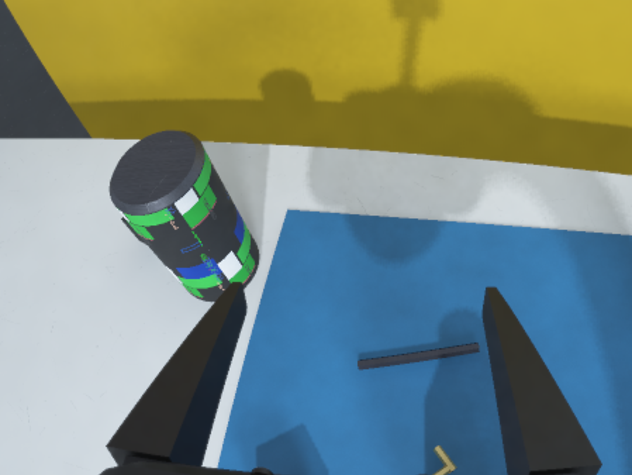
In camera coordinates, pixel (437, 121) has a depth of 0.728 m.
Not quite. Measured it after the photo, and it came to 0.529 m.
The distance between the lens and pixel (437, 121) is 0.529 m.
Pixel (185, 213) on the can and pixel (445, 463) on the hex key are 0.155 m apart.
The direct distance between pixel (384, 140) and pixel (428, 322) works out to 0.366 m.
